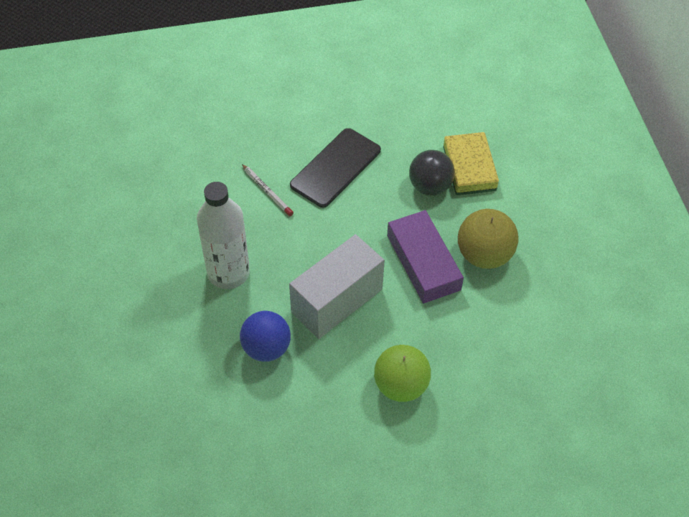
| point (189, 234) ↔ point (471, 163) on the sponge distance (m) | 0.43 |
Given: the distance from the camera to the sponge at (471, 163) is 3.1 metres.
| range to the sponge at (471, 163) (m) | 3.1 |
